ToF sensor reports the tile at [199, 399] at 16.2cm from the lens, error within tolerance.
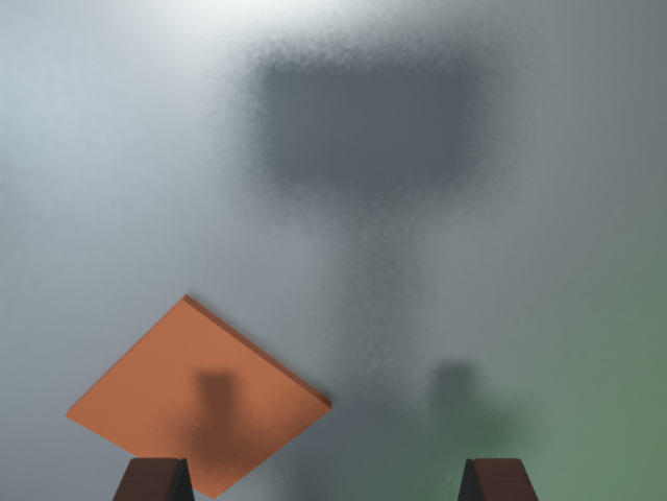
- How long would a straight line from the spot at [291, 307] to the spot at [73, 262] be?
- about 6.9cm
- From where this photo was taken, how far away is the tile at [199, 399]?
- 16.2cm
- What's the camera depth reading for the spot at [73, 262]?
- about 14.1cm
